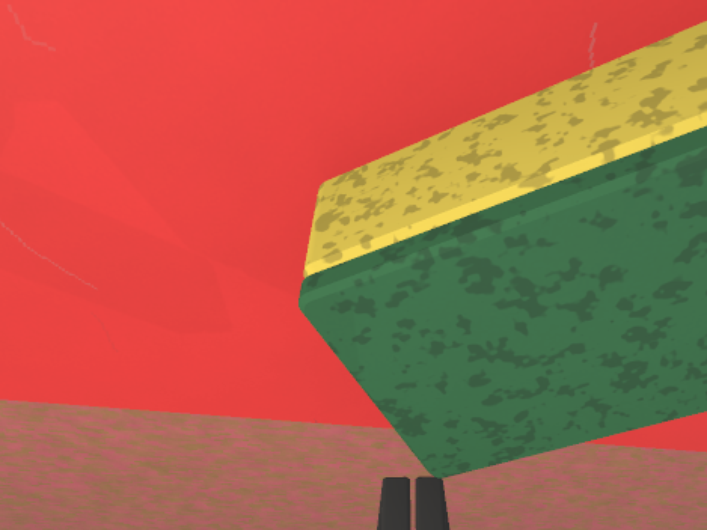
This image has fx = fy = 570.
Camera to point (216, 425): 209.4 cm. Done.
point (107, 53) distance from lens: 12.9 cm
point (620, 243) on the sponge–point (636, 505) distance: 277.8 cm
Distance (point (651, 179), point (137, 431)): 229.5 cm
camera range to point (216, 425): 209.4 cm
